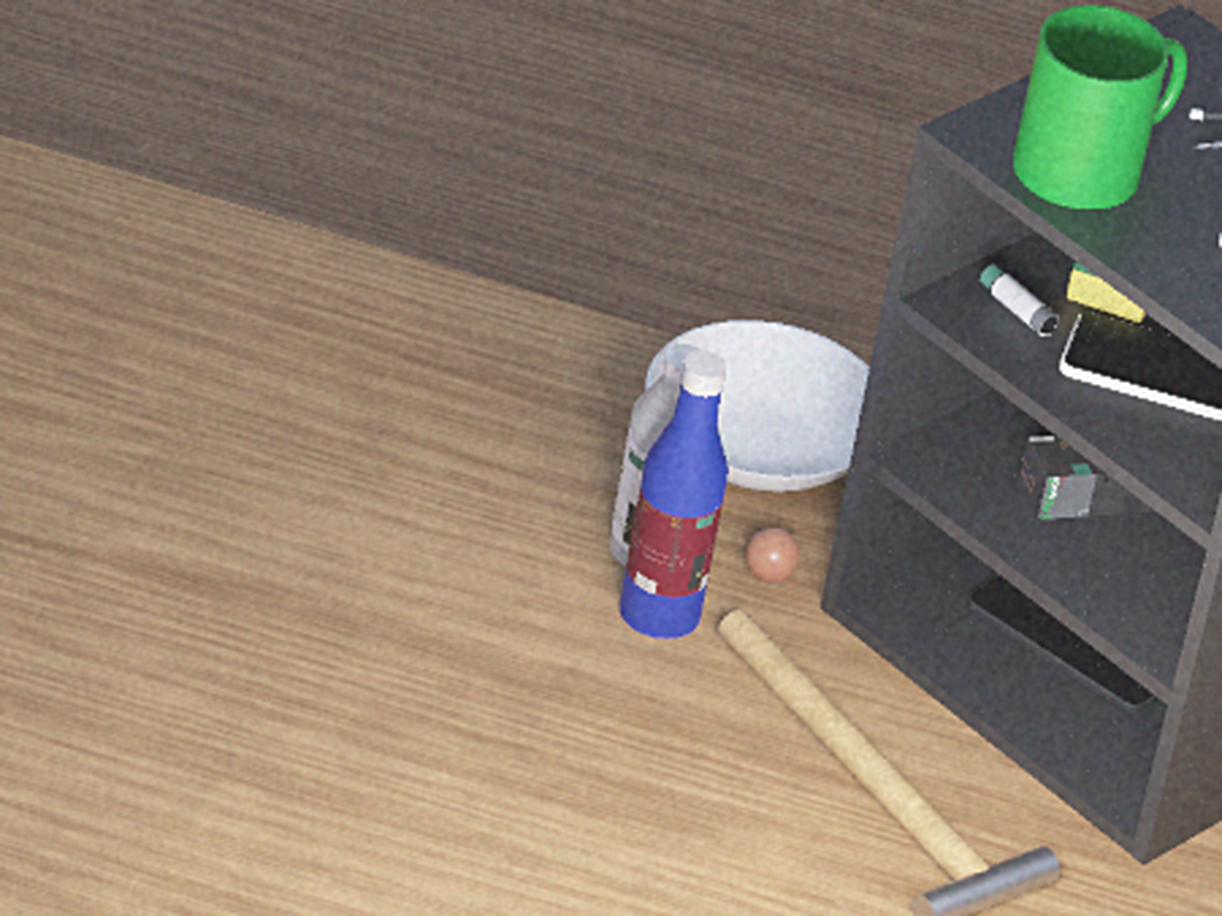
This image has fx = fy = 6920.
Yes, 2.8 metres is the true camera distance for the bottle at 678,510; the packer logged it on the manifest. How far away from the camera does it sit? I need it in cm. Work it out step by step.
Depth ≈ 280.0 cm (from the question)
No estimate is needed, so the answer is 280.0 cm.
